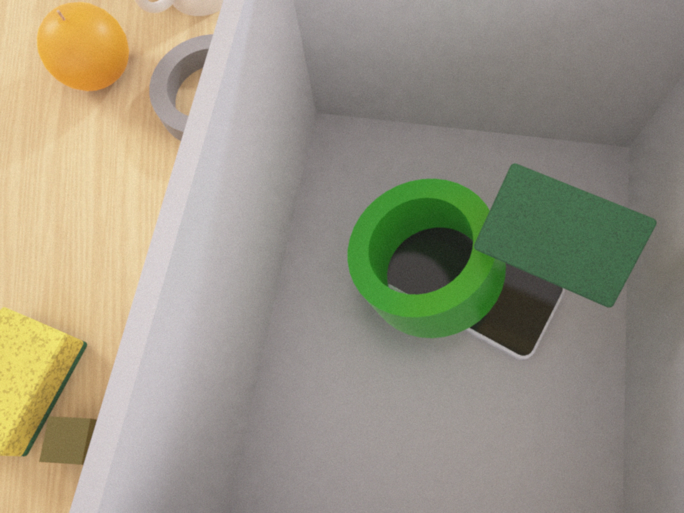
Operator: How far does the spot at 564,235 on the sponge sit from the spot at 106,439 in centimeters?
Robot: 27.2 cm
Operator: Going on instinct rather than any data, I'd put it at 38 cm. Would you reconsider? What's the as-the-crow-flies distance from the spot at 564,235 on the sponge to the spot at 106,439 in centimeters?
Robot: 27.2 cm
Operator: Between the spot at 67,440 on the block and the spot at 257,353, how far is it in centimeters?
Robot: 15 cm
